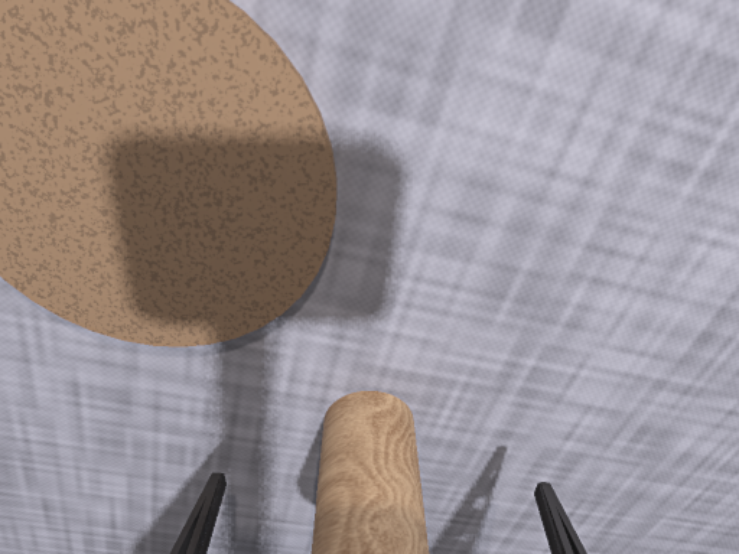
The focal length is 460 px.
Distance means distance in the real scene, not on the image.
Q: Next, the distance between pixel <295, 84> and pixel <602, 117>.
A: The 3D distance between pixel <295, 84> and pixel <602, 117> comes to 6.4 cm.
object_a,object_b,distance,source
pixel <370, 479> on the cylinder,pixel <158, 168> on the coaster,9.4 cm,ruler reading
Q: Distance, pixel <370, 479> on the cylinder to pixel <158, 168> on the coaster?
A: The Euclidean distance from pixel <370, 479> on the cylinder to pixel <158, 168> on the coaster measures 9.4 cm.
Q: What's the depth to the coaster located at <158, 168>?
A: Relative to the camera, the coaster located at <158, 168> sits at a depth of 10.6 cm.
